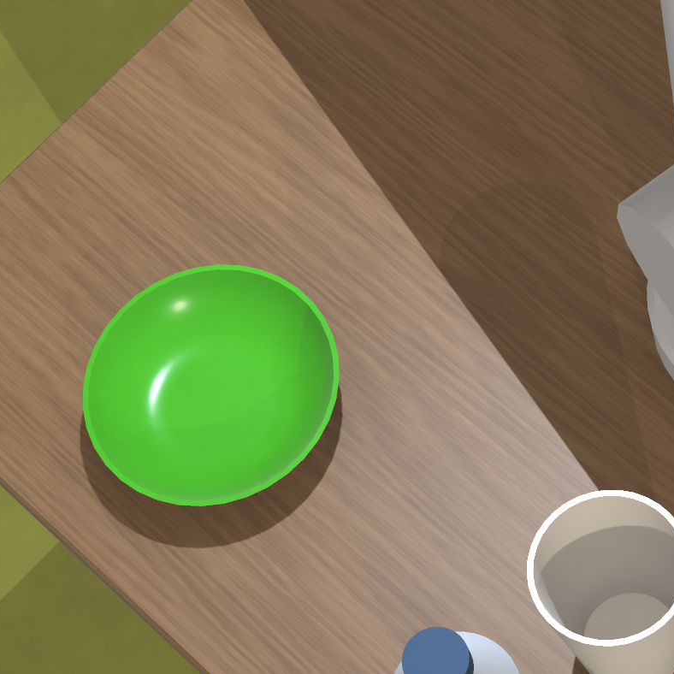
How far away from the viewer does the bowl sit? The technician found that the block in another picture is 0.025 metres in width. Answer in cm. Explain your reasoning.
True size: about 13.9 cm
Edges: (118, 477), (303, 292)
Apparent size = sqrt((303 - 118)^2 + (477 - 292)^2) = 262 px
Focal length: about 2690 px
Depth = focal length * true size / apparent size = 2690 * 13.9 / 262 = 142.7 cm
